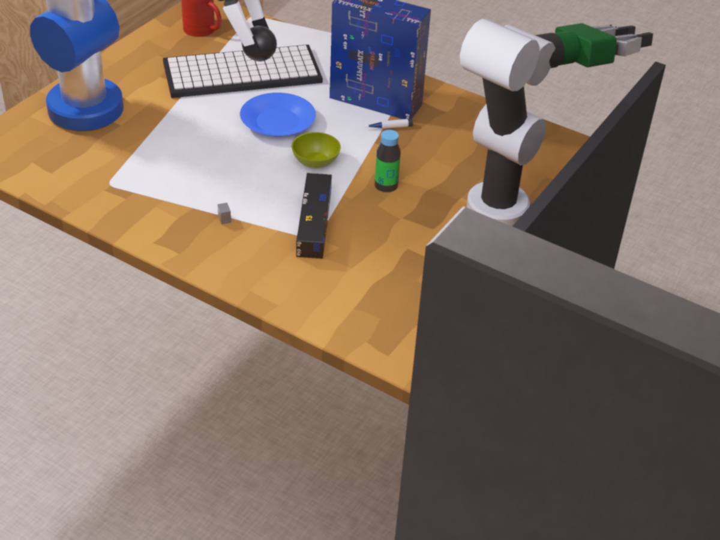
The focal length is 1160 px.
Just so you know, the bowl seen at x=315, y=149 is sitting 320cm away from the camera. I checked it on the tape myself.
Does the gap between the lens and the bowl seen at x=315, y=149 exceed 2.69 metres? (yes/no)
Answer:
yes
